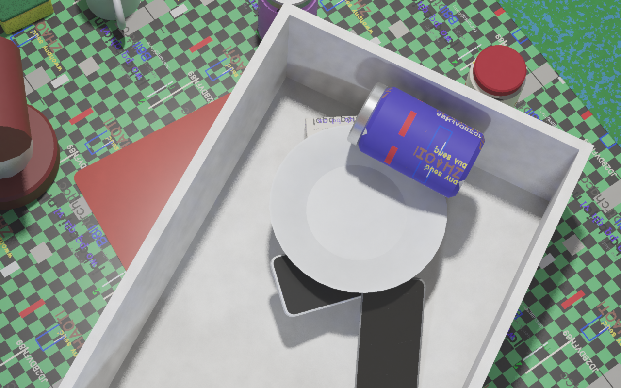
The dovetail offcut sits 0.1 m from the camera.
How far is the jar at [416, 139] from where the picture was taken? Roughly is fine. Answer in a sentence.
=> It's about 1.5 m away.
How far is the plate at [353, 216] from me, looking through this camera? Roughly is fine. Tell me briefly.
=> 1.6 m or so.
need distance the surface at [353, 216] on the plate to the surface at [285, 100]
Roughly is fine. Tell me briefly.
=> Straight line: 0.2 m.
